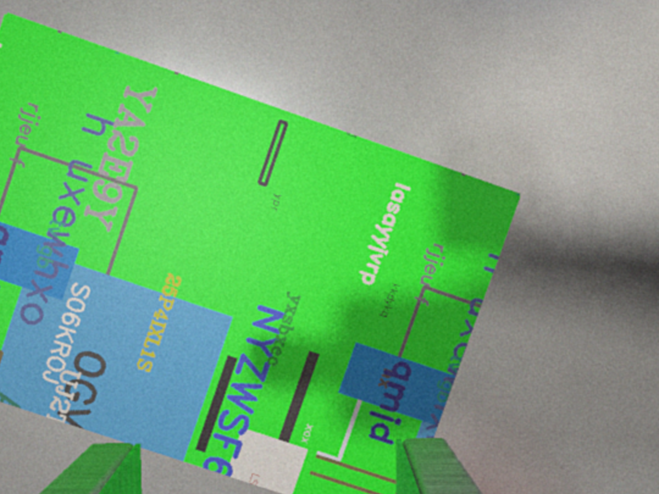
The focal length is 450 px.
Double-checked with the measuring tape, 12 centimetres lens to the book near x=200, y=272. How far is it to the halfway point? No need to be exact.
6 centimetres
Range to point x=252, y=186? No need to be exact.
About 12 centimetres
